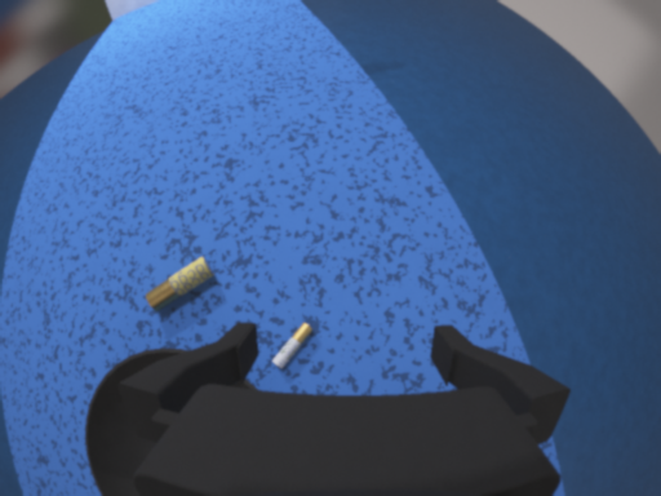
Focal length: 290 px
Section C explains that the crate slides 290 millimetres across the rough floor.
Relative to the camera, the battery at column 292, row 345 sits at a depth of 234 millimetres.
